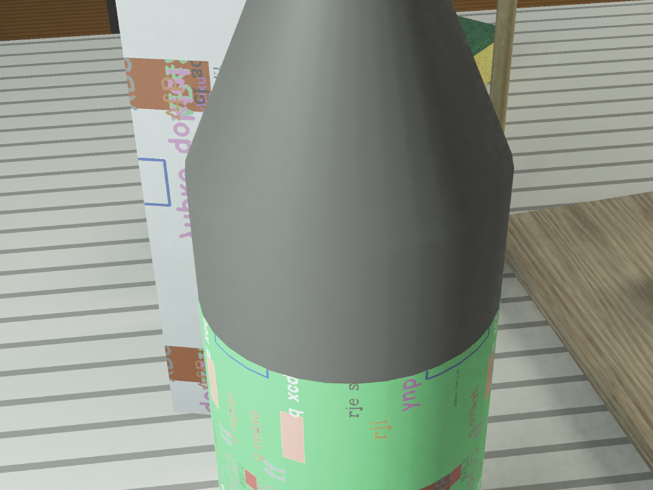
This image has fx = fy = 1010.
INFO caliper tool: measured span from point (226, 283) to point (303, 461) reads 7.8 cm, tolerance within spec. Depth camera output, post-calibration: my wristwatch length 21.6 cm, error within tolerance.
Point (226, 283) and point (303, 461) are 7.8 cm apart.
